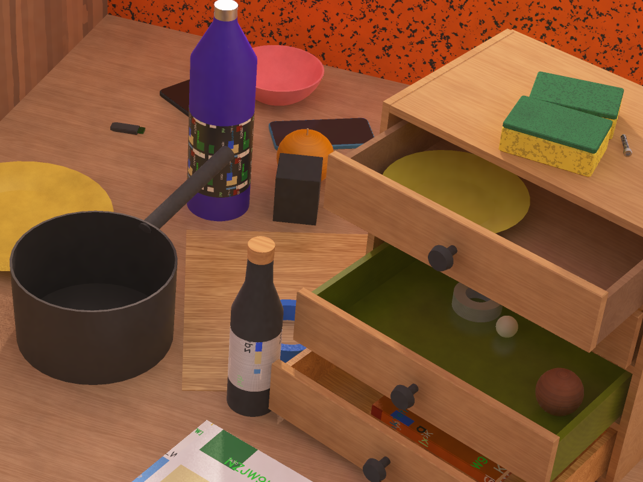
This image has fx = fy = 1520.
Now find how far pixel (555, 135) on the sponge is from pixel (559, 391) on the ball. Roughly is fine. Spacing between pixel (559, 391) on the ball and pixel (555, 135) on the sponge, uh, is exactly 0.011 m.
That 0.011 m doesn't fit this picture. I'd estimate 0.3 m.
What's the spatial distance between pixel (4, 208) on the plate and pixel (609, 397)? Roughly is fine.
That's roughly 0.9 m.
